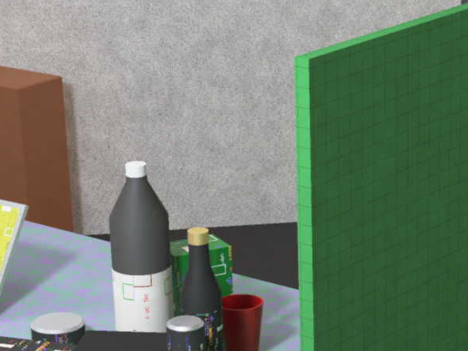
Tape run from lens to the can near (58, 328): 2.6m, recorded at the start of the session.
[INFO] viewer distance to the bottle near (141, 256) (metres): 2.4
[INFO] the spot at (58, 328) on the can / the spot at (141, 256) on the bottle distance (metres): 0.2
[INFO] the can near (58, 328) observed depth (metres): 2.6
